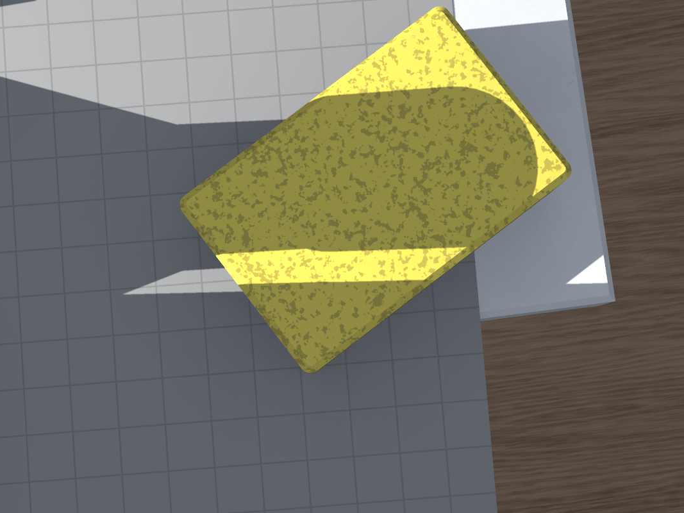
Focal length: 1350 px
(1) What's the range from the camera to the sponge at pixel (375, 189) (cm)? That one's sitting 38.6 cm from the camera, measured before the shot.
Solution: 38.6 cm.
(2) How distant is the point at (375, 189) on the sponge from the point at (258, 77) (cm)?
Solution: 6.2 cm.
